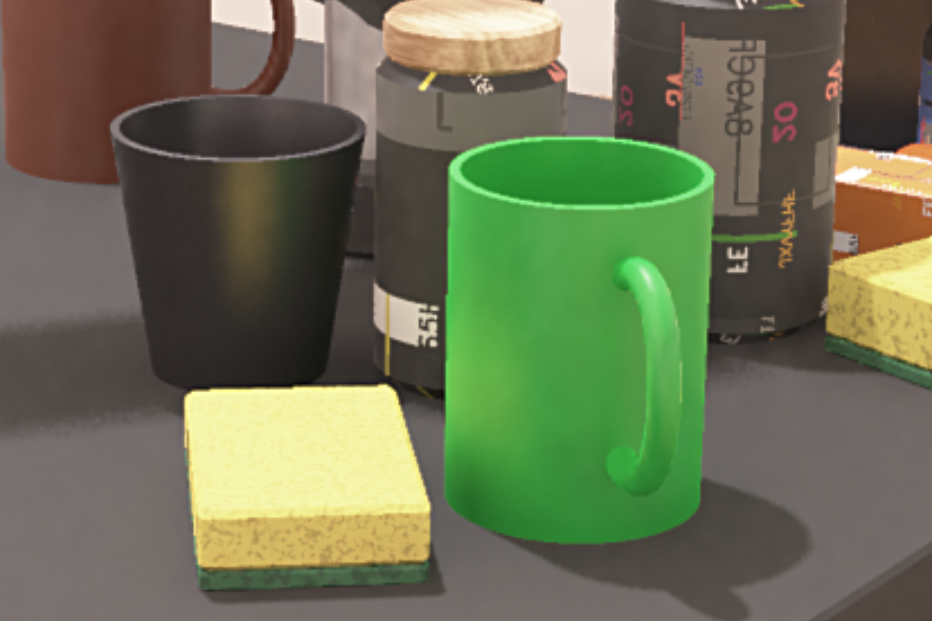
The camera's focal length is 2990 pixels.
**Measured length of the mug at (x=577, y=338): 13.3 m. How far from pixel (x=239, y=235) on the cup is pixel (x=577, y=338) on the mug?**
About 15.9 cm.

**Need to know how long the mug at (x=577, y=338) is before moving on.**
That 13.3 m doesn't fit this picture. I'd estimate 13.3 cm.

